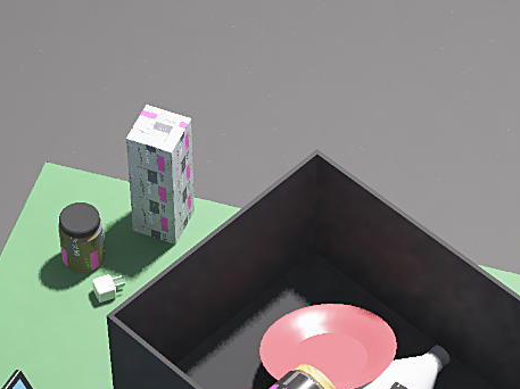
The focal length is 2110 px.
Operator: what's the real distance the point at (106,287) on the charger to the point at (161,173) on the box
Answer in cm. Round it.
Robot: About 18 centimeters.
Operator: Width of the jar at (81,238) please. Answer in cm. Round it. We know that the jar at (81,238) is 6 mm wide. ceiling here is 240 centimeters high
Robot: I think there's been a mix-up: it looks like 6 centimeters, not 6 mm.
